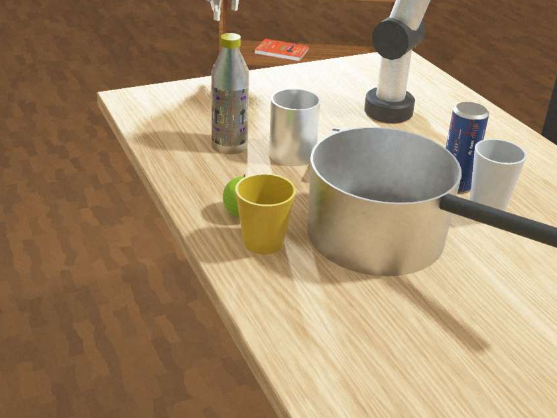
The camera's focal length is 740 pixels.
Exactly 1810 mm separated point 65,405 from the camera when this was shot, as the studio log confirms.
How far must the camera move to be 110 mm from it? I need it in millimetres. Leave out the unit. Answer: 1700
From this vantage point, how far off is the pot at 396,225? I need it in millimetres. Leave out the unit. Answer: 917
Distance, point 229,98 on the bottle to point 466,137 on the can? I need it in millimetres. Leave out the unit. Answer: 365
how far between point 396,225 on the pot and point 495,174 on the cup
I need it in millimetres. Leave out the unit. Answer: 203
